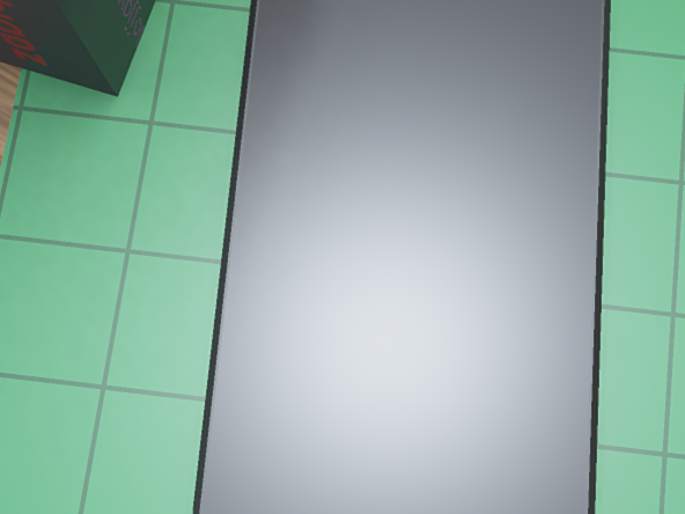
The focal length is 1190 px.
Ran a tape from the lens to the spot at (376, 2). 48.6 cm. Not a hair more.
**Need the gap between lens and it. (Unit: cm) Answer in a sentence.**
The distance between the lens and the spot at (376, 2) is 48.6 cm.

